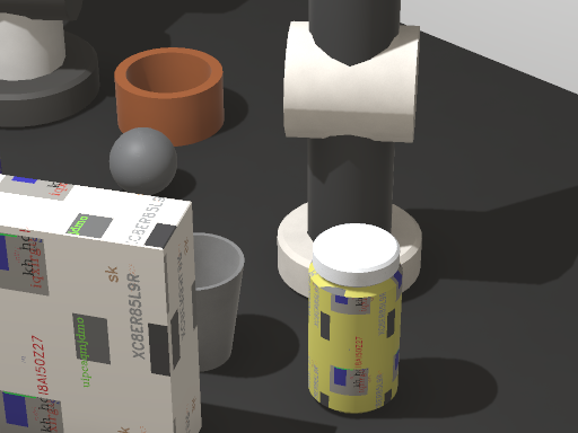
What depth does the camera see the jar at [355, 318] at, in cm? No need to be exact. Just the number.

108

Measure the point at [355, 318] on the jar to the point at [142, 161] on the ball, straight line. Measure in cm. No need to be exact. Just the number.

32

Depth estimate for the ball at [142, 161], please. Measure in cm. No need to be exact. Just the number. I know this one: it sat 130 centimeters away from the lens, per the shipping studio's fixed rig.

130

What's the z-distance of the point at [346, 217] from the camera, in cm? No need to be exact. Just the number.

119

